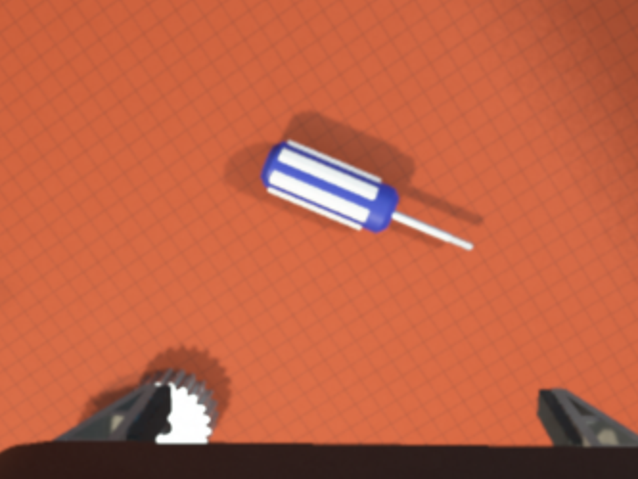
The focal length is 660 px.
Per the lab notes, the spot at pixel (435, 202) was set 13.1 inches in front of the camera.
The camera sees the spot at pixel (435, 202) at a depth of 13.1 inches.
